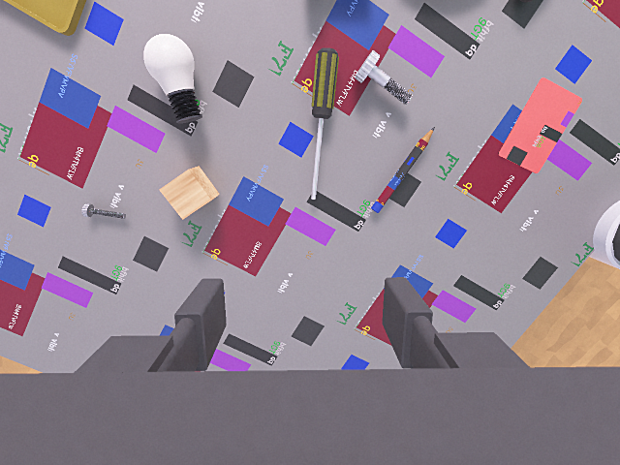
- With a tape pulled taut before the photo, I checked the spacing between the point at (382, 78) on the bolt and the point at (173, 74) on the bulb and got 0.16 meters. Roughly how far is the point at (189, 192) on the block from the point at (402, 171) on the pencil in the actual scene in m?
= 0.184
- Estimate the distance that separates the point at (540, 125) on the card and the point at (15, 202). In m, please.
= 0.476
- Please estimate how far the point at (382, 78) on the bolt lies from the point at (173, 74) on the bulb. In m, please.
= 0.16
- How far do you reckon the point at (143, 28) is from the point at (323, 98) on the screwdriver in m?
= 0.153
